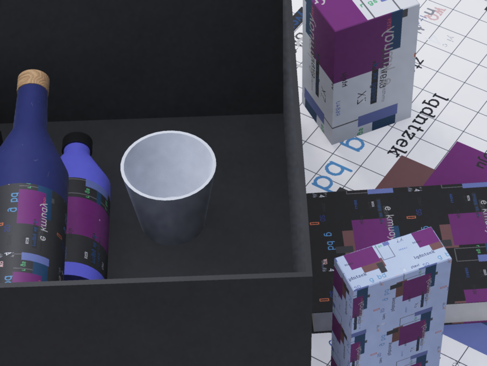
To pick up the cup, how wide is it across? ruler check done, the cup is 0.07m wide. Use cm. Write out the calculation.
Actual size = 7.0 cm (as stated)
So the width is 7.0 cm.
